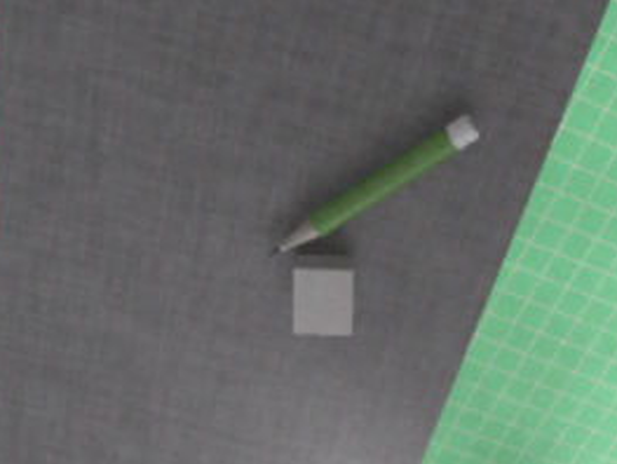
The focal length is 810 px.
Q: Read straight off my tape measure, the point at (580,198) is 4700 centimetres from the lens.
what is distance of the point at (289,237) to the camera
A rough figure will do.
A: 37 centimetres
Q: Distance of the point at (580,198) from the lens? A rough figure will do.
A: That 4700 centimetres doesn't fit this picture. I'd estimate 37 centimetres.
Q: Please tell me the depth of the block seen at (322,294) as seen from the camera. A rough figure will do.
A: 37 centimetres
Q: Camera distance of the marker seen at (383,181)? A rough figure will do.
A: 35 centimetres
